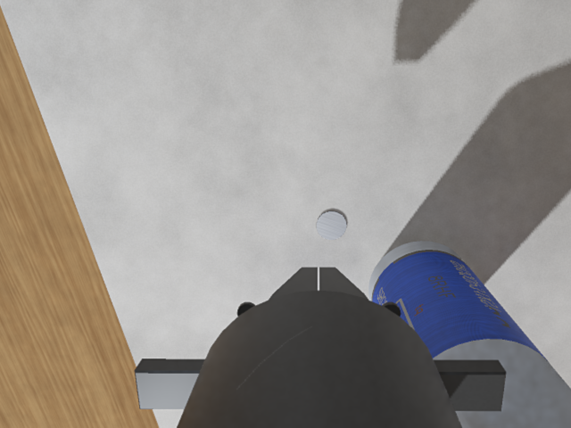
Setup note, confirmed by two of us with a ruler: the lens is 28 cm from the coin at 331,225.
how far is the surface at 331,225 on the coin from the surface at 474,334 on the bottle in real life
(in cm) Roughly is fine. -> 12 cm
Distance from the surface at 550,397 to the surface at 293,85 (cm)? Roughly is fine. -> 20 cm
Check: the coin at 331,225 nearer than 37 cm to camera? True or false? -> True
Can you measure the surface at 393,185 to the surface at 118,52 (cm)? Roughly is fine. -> 18 cm
